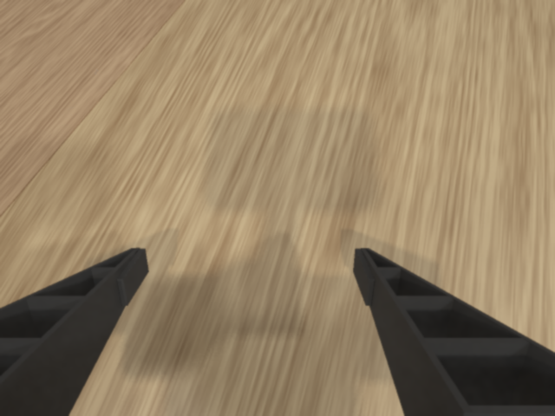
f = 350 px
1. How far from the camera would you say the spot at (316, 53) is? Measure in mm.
235mm or so.
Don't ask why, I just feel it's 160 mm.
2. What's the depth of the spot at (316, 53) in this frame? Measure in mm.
235mm or so.
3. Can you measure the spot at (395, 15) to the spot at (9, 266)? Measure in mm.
Around 282mm, point to point.
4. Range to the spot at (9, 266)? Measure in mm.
It's 177mm away.
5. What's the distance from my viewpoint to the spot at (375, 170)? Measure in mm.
The spot at (375, 170) sits about 197mm away.
